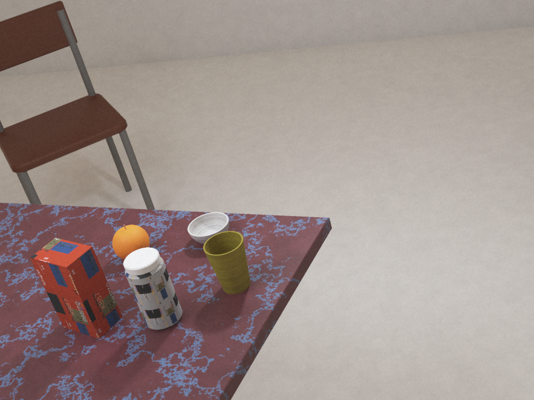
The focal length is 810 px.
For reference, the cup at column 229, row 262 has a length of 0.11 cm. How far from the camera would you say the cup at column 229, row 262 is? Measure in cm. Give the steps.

0.11 cm can't be right, so I'll go by the picture.
Physical span ≈ 11.5 cm
Edges: (218, 233), (246, 289)
Apparent span = √((246 - 218)² + (289 - 233)²) = 63 px
Distance from the camera = focal length · physical span / apparent span = 810 · 11.5 / 63 = 147.9 cm
